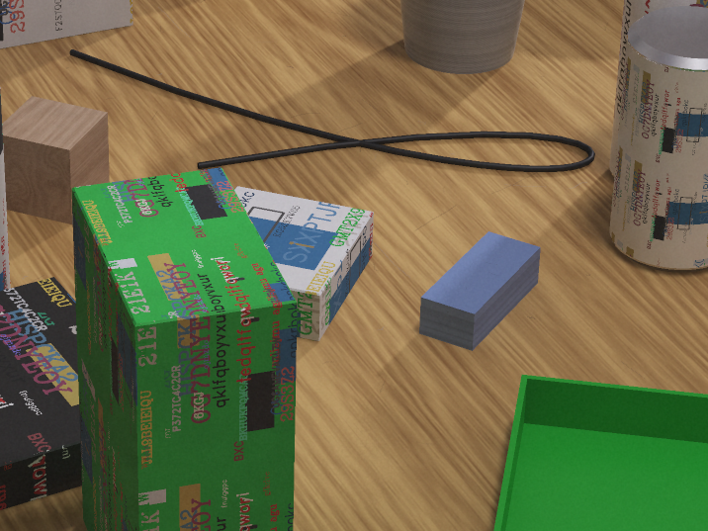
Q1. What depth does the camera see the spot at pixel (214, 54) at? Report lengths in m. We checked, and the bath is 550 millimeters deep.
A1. Approximately 1.537 m.

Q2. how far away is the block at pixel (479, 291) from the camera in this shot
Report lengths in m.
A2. Approximately 1.285 m.

